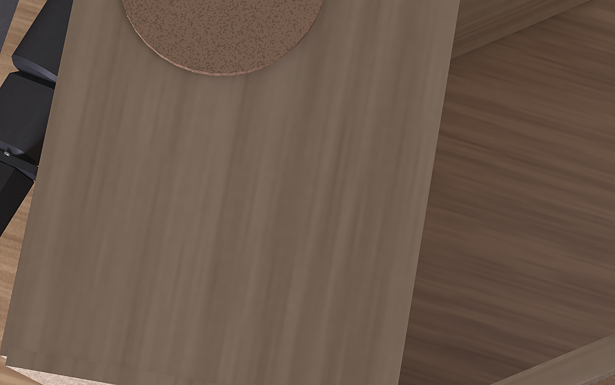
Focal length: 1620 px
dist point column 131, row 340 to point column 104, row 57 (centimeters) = 12.3
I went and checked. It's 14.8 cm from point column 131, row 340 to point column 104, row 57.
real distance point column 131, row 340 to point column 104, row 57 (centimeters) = 14.8
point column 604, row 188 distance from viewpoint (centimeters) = 137
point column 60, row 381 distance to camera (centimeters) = 86.9
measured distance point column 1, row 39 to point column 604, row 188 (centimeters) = 122.4
